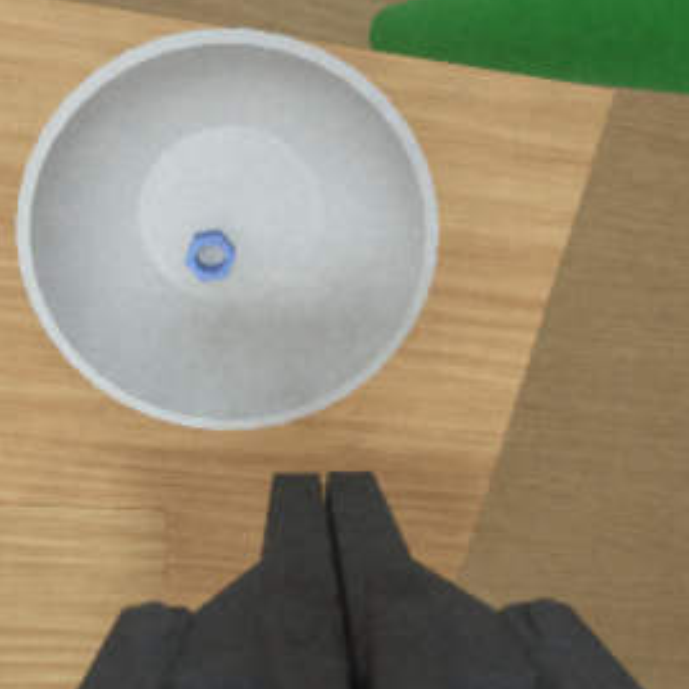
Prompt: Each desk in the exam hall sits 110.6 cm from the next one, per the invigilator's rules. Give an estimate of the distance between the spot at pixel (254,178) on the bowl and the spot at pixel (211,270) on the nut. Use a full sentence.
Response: Measured in 3D, the distance from the spot at pixel (254,178) on the bowl to the spot at pixel (211,270) on the nut is 2.9 cm.

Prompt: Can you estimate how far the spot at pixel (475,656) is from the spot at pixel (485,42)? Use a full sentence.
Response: The Euclidean distance from the spot at pixel (485,42) to the spot at pixel (475,656) measures 53.6 cm.

